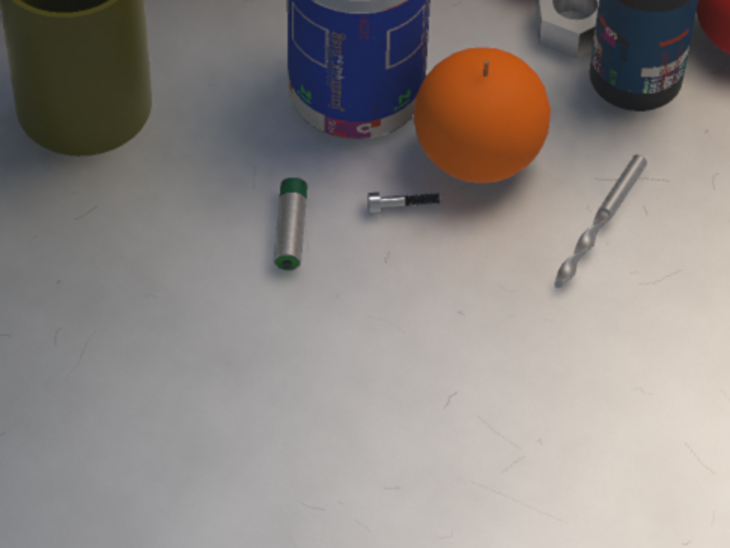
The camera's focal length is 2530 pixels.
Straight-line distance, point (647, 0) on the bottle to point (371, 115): 0.16 m.
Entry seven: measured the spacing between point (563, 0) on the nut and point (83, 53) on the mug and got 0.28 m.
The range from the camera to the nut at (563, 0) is 1.39 m.
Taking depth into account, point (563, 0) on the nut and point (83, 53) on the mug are 0.28 m apart.
